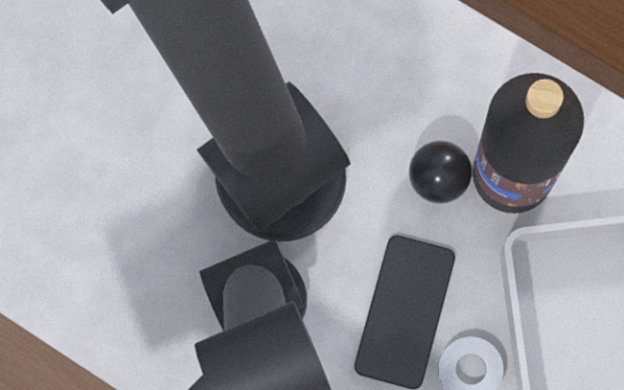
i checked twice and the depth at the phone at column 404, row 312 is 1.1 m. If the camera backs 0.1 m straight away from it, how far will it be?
1.2 m

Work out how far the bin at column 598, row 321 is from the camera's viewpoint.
1.09 m

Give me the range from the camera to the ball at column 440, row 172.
1.07 m

